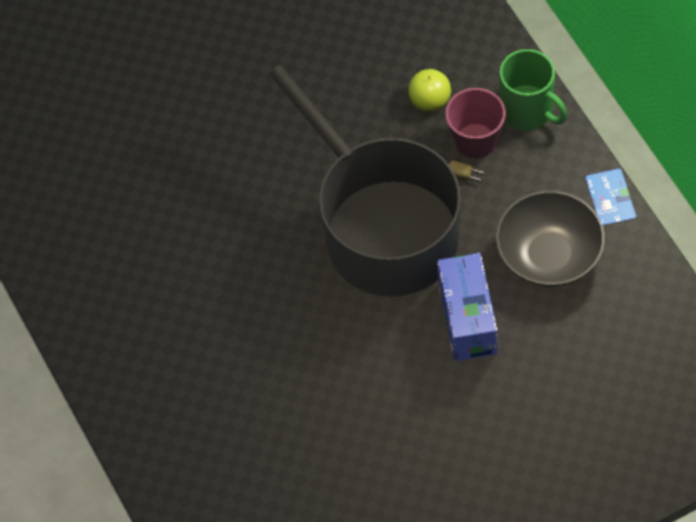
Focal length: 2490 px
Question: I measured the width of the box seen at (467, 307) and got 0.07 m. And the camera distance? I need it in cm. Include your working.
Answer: True size = 7.0 cm (from the question)
Opposite edges: (444, 312), (490, 302)
Size in the image = sqrt((490 - 444)**2 + (312 - 302)**2) = 47 px
Distance = focal length * true size / size in the image = 2490 * 7.0 / 47 = 370.9 cm
